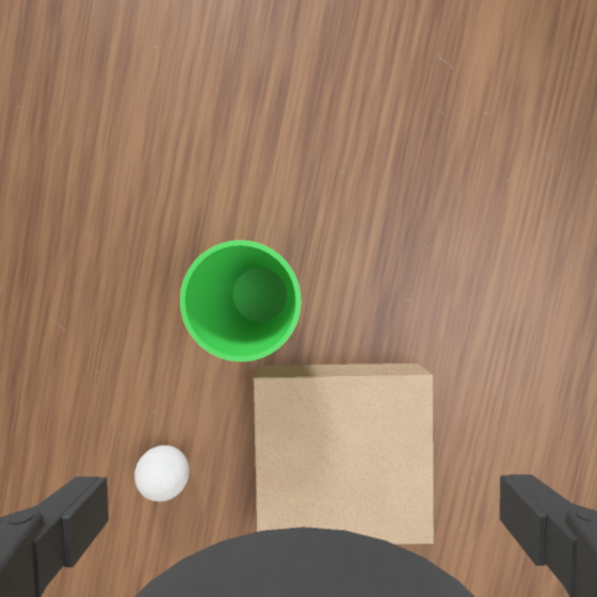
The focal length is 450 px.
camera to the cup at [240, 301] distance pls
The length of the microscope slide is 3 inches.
I'd say 14.8 inches.
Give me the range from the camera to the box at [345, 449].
That's 13.2 inches.
